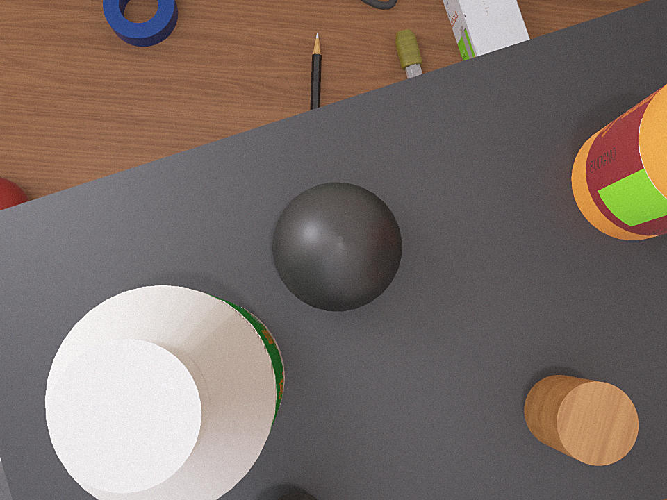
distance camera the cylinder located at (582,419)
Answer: Around 24 cm.
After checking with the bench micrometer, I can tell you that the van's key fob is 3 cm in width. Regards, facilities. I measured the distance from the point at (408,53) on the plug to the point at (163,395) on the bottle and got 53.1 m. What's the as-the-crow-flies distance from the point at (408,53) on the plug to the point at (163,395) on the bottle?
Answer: About 53.1 cm, going by the photo. Is 53.1 m a typo?
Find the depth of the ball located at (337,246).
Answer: The camera is 23.7 cm from the ball located at (337,246).
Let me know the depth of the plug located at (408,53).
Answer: Approximately 64.1 cm.
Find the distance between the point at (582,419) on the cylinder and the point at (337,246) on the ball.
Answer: It comes to 9.2 cm.
